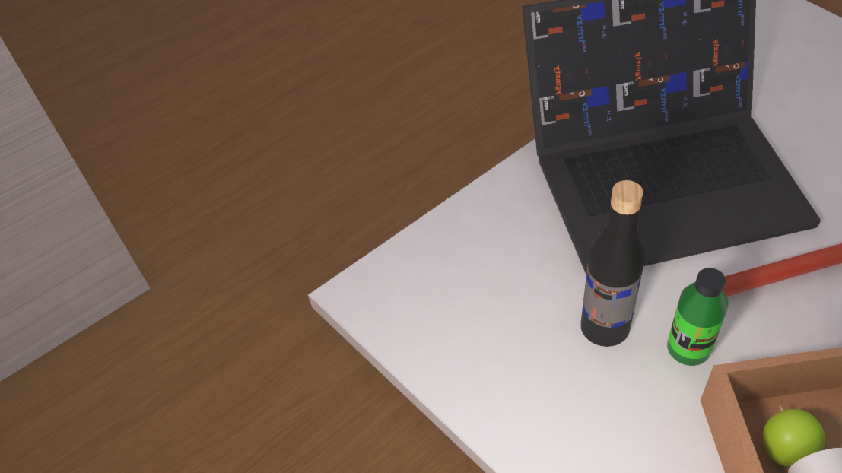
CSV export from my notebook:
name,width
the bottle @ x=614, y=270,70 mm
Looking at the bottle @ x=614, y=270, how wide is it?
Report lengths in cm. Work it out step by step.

Physical span = 7.0 cm (from the question)
Answer: 7.0 cm
